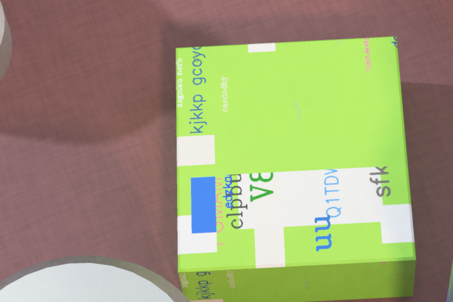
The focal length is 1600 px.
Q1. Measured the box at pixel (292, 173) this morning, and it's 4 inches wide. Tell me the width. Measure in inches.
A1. 4

